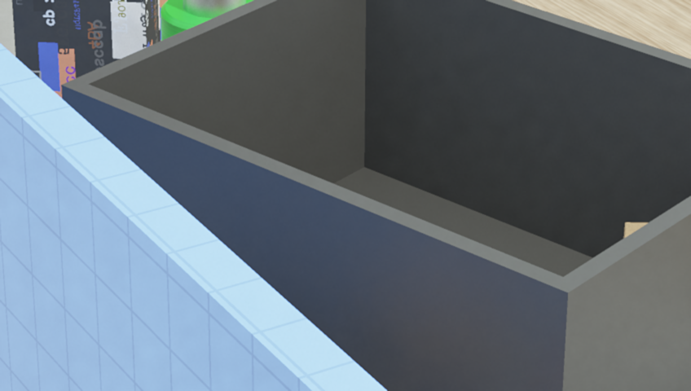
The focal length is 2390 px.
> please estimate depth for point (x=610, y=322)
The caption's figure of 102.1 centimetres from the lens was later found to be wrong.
134.8 centimetres.
